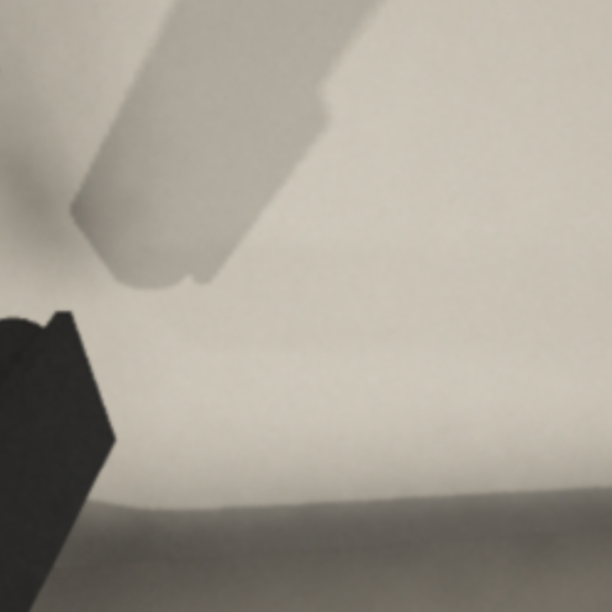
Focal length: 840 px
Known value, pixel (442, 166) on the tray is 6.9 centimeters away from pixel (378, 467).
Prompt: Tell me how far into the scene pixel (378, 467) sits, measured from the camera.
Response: 15.4 centimeters

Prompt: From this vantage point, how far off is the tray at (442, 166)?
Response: 10.4 centimeters

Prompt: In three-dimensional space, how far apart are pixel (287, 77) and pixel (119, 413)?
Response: 6.4 centimeters

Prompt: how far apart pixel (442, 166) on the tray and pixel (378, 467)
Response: 6.9 centimeters

